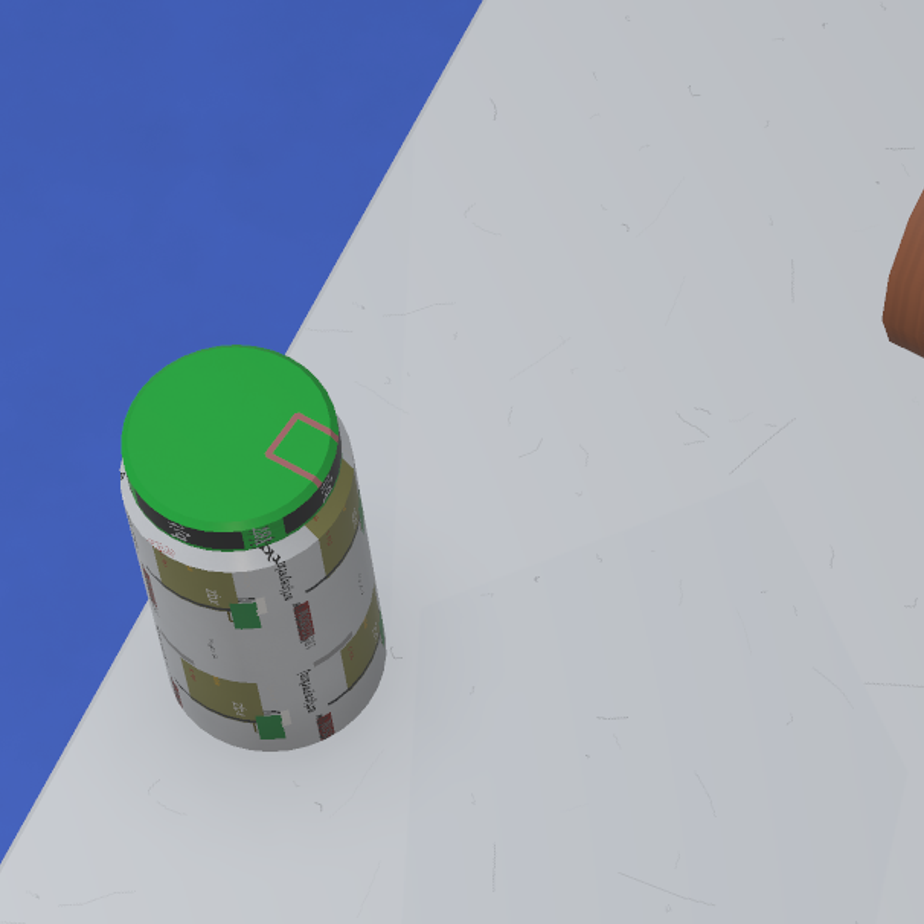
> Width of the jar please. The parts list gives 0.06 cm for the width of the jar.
Roughly 0.06 m. The 0.06 cm figure must have the wrong number or unit.
